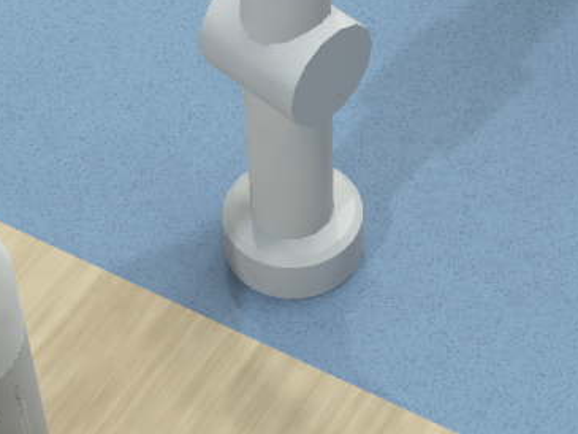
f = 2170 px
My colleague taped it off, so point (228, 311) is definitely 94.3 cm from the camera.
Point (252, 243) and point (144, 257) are 5.9 cm apart.
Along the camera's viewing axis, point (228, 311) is 94.3 cm out.
